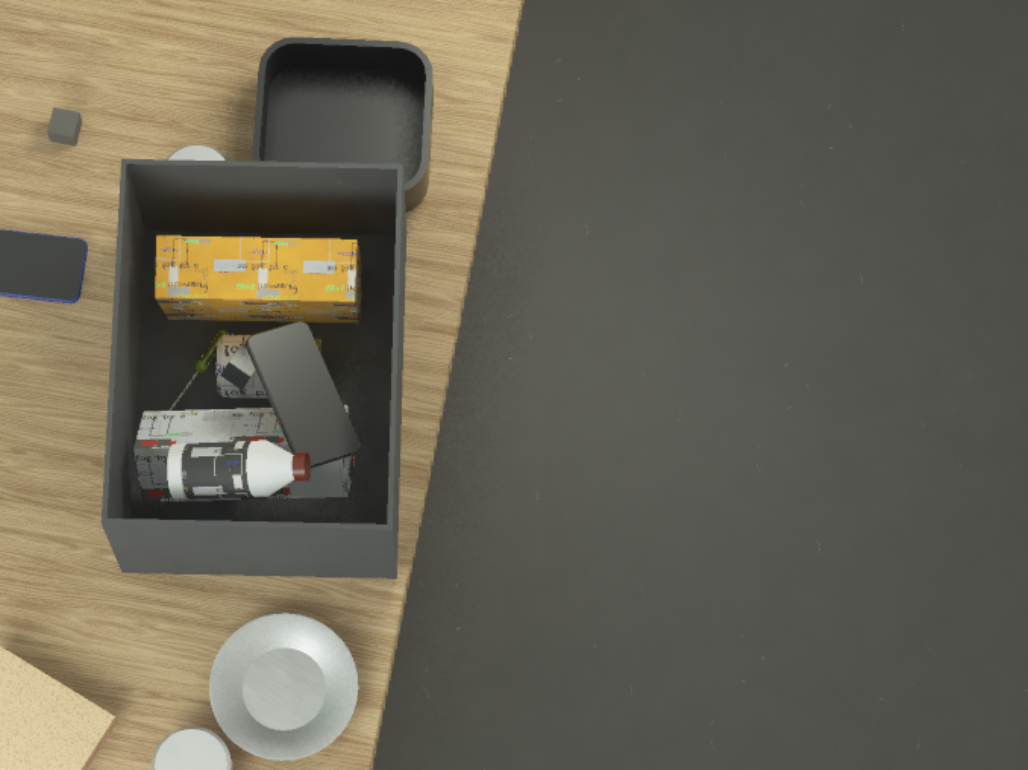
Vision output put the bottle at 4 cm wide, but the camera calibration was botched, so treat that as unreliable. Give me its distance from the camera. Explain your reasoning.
Physical size ≈ 5.7 cm
Opposite edges: (237, 441), (239, 496)
Size in pixels = √((239 - 237)² + (496 - 441)²) = 55 px
Focal length ≈ 3400 px
Depth = focal length · physical size / size in pixels = 3400 · 5.7 / 55 = 352.4 cm
